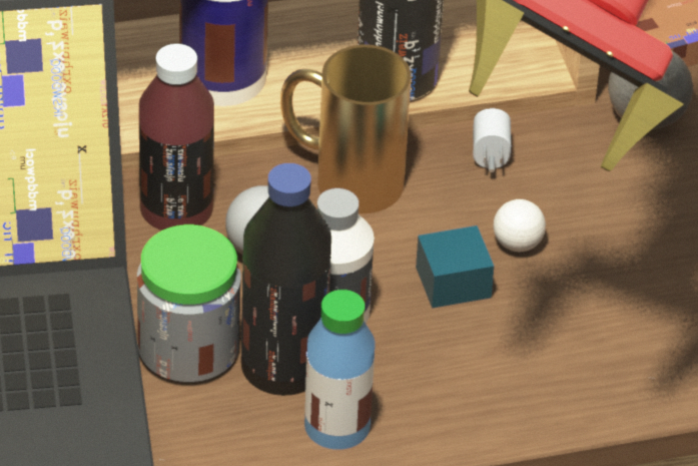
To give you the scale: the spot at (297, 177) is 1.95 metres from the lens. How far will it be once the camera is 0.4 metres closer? 1.55 metres
